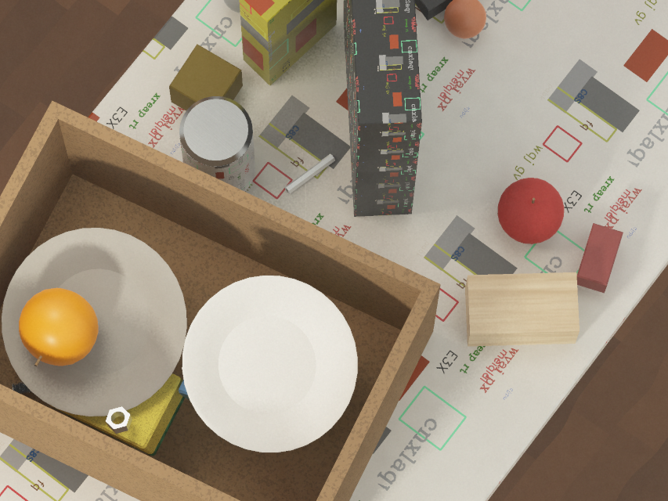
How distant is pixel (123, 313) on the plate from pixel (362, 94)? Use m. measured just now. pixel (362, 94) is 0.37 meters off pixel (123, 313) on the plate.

From what you told me, 0.37 m.

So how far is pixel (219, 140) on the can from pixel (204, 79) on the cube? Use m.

It comes to 0.13 m.

